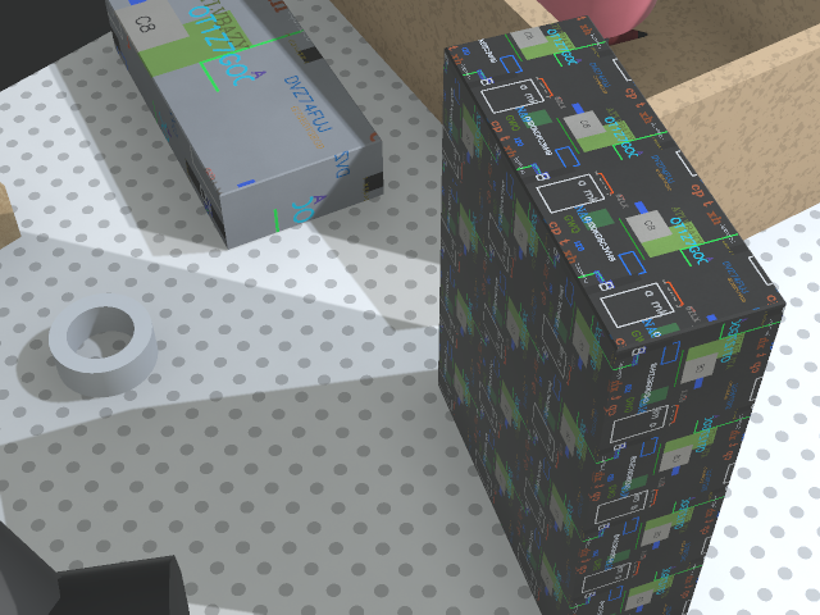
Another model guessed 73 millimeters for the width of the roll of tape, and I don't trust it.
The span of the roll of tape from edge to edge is 47 millimeters.
